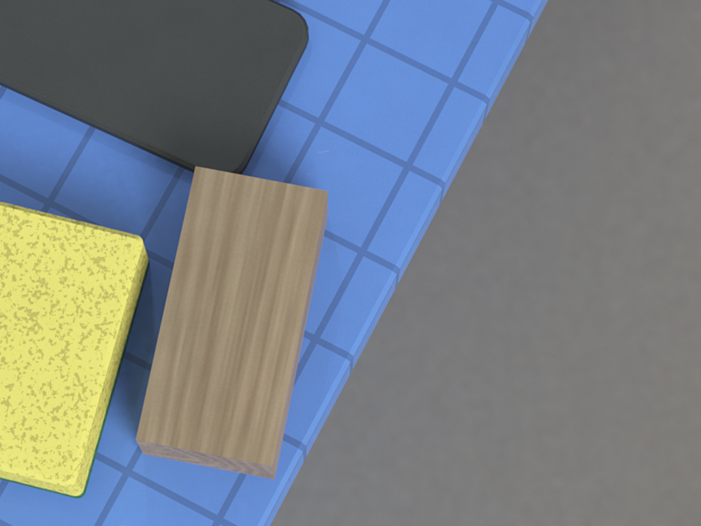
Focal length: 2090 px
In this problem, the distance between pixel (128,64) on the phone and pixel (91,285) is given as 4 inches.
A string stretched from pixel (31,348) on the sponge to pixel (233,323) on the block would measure 3 inches.
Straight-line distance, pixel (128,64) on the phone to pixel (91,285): 4 inches.
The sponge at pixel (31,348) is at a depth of 31 inches.
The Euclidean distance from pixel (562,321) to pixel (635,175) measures 6 inches.
